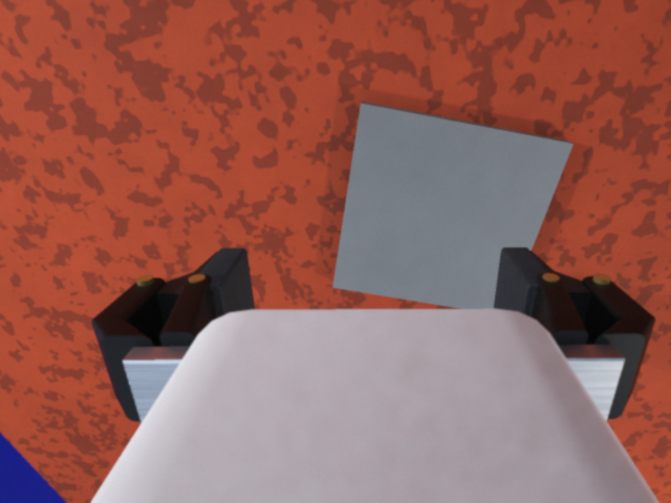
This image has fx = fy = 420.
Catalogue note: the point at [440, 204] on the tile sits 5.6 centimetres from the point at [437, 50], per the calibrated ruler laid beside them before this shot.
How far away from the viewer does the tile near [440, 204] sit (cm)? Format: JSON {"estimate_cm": 16.6}
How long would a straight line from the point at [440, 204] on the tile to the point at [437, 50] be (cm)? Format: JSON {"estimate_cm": 5.6}
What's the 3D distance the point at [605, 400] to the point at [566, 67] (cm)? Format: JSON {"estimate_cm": 11.9}
